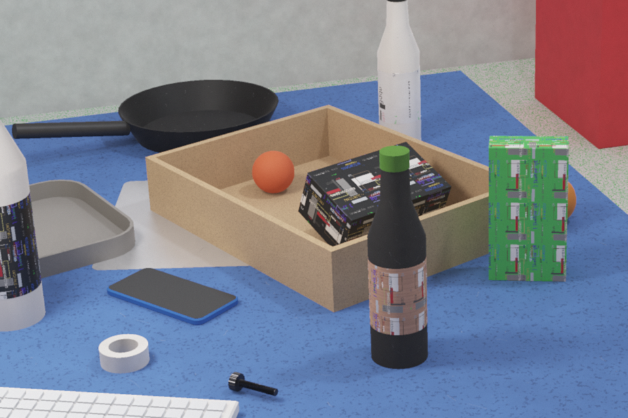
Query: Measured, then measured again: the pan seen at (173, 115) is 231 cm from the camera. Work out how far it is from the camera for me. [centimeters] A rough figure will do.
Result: The camera is 231 cm from the pan seen at (173, 115).
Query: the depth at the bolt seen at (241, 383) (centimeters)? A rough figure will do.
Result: Depth: 151 cm.
